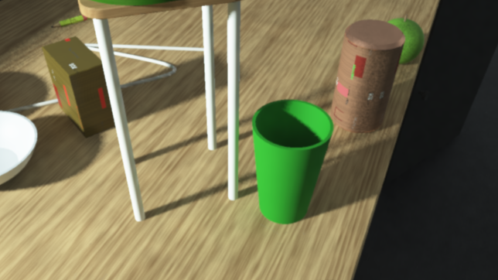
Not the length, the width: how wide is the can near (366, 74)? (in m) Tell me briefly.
Maybe 0.064 meters.

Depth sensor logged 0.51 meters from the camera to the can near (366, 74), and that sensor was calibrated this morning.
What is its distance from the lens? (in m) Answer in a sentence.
I'll go with the given 0.51 meters.

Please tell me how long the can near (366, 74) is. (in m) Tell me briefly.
0.127 meters.

